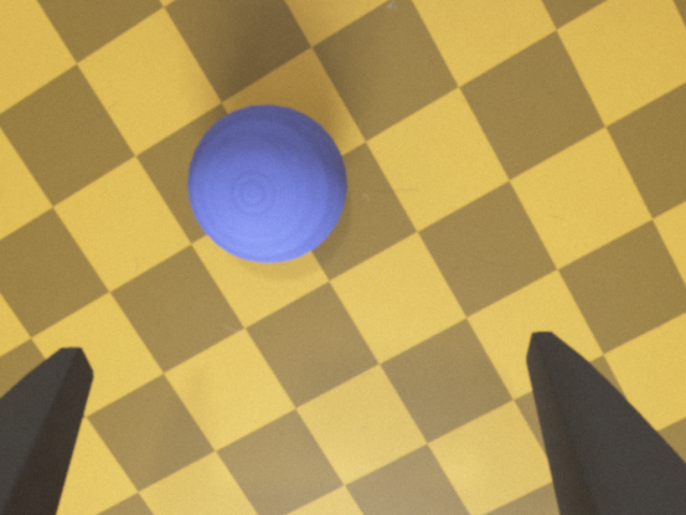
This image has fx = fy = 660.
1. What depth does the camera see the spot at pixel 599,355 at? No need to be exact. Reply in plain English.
Relative to the camera, the spot at pixel 599,355 sits at a depth of 8 in.
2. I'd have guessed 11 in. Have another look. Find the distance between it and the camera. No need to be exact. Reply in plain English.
The depth of the spot at pixel 599,355 is 8 in.
